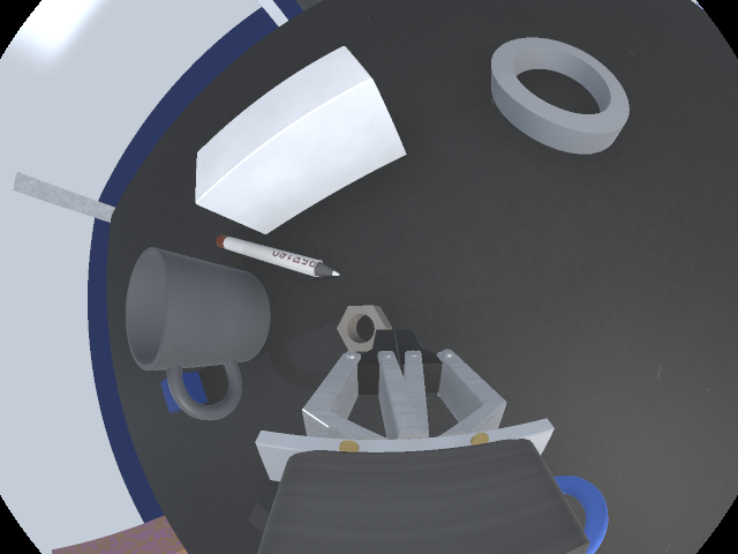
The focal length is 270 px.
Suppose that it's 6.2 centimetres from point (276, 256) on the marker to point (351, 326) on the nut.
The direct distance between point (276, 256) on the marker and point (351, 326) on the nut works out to 6.2 centimetres.
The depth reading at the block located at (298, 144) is 10.9 centimetres.
